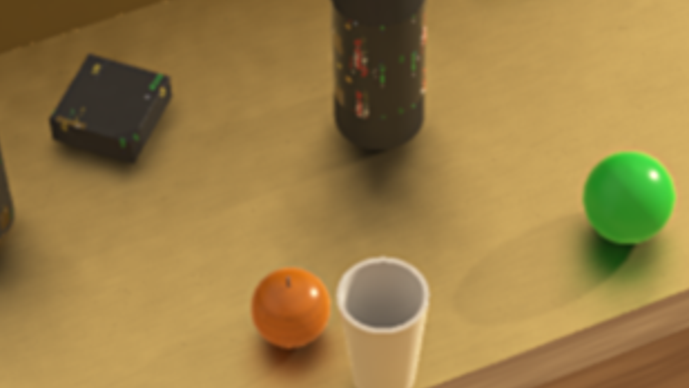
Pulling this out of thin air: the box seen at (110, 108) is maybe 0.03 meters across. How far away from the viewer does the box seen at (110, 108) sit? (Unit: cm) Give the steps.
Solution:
Actual span ≈ 8.2 cm
Endpoints: (63, 94), (158, 121)
Span in pixels = √((158 − 63)² + (121 − 94)²) = 99 px
Focal length ≈ 2170 px
Distance = focal length × actual span / span in pixels = 2170 × 8.2 / 99 = 179.7 cm
